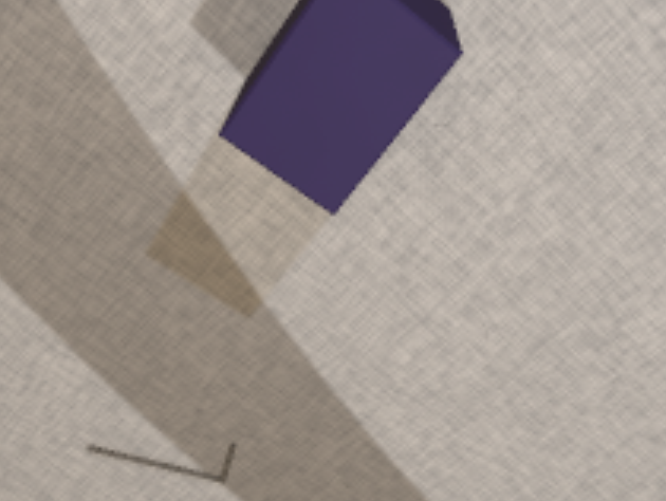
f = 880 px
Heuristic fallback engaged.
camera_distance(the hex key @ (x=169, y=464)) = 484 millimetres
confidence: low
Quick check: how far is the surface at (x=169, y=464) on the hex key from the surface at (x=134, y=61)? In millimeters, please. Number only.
194
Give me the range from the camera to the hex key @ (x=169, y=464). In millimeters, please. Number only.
432
